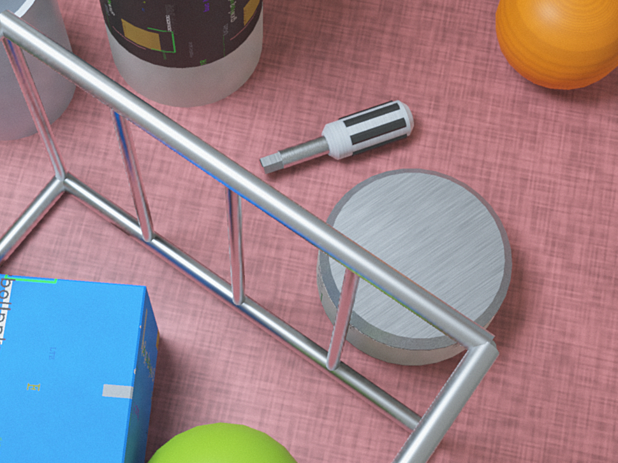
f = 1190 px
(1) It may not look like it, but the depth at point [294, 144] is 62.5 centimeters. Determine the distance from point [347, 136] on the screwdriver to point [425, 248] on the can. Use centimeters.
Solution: 7.8
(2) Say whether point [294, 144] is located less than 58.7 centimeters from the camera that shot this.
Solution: no
